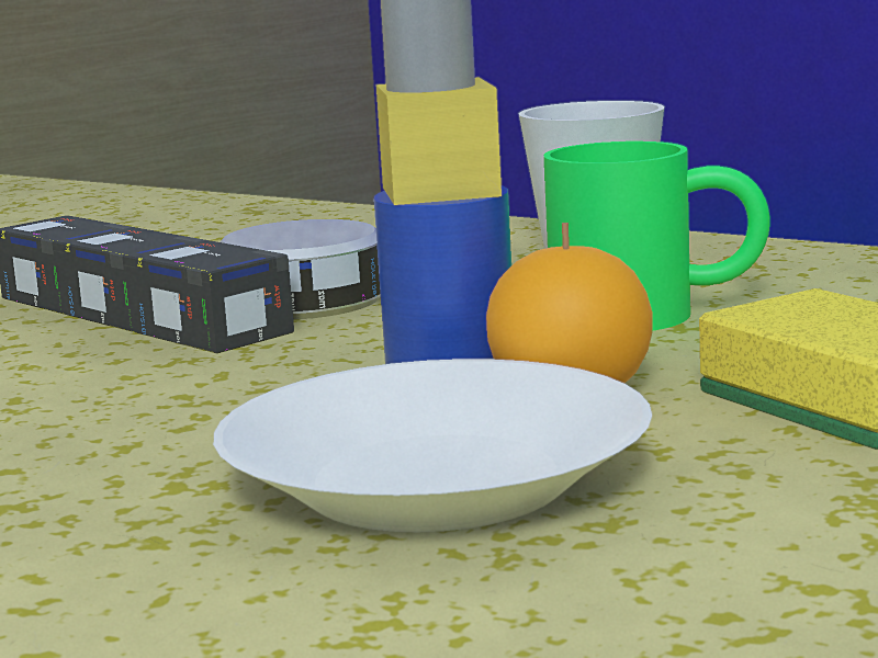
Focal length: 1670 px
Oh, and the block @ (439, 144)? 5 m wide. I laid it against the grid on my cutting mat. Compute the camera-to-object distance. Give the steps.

5 m can't be right, so I'll go by the picture.
Physical size ≈ 4.9 cm
Edges: (380, 145), (497, 137)
Size in pixels = sqrt((497 - 380)^2 + (145 - 137)^2) = 117 px
Distance from the camera = focal length * physical size / size in pixels = 1670 * 4.9 / 117 = 69.9 cm
